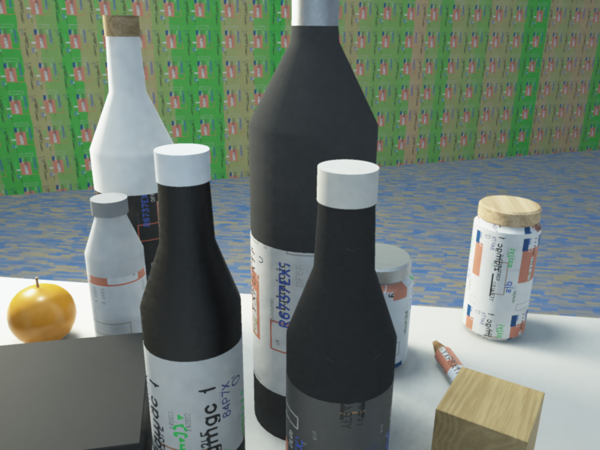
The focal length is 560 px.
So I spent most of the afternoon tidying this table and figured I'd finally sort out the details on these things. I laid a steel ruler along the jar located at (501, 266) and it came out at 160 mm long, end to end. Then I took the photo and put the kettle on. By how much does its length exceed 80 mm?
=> 80 mm
